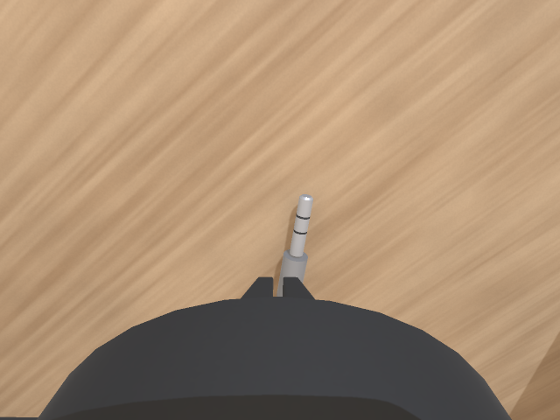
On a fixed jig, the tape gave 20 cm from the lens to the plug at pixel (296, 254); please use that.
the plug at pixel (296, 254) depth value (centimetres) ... 20
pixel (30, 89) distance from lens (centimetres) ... 16.9
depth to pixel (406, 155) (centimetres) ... 19.3
